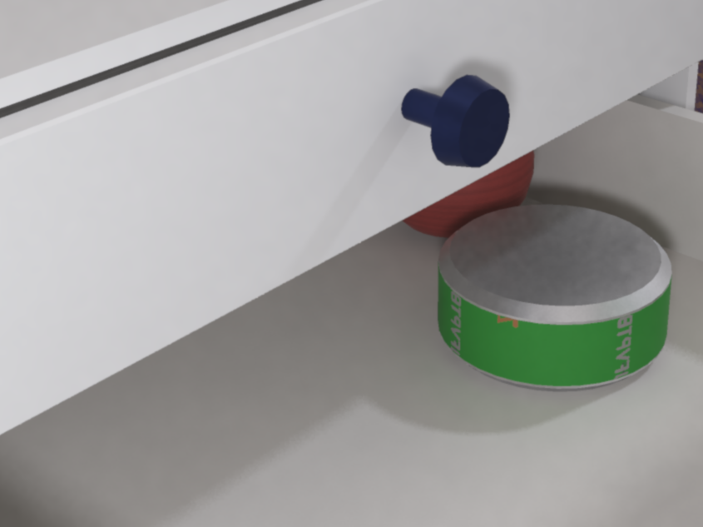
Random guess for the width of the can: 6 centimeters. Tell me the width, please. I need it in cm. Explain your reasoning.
Distance from the camera ≈ 53.7 cm
Edge pixels: (438, 298), (669, 298)
Apparent size = 669 - 438 = 231 px
Focal length ≈ 1500 px
True size = distance from the camera * apparent size / focal length = 53.7 * 231 / 1500 = 8.3 cm
